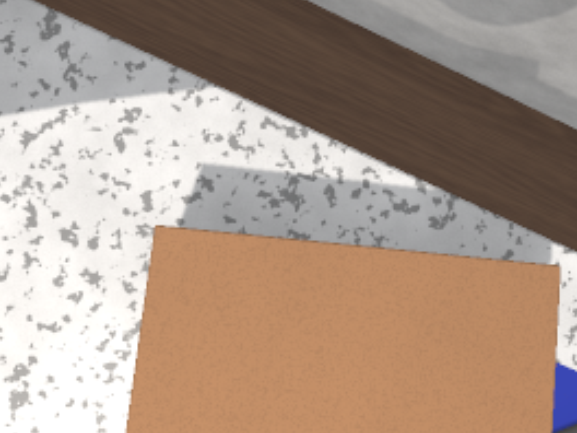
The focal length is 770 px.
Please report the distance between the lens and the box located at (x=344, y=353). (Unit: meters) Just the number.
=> 0.339
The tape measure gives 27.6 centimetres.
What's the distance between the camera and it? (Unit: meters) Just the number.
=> 0.276
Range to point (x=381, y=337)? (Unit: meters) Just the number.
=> 0.277
